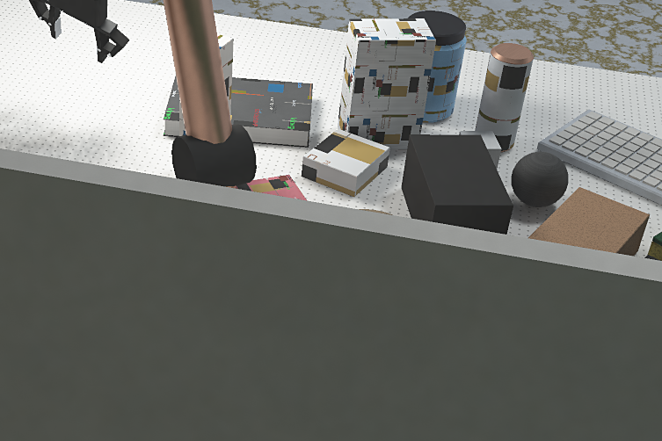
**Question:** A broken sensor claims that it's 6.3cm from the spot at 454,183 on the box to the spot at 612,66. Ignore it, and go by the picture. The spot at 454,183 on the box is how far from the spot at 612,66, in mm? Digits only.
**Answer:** 2293

